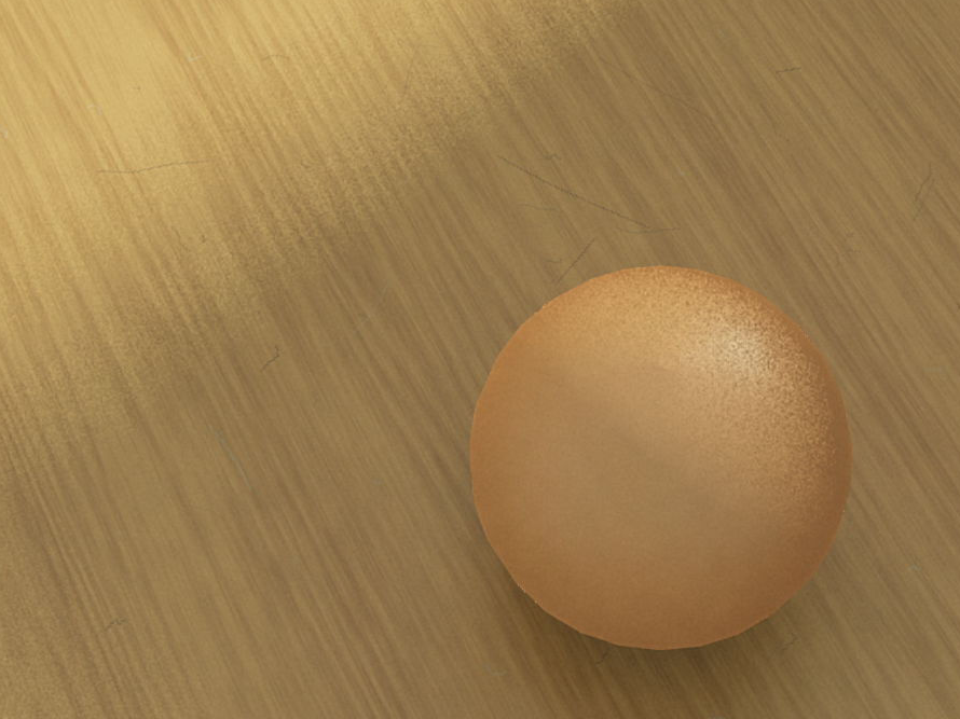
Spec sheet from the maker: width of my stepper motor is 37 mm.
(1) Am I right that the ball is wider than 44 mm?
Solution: yes
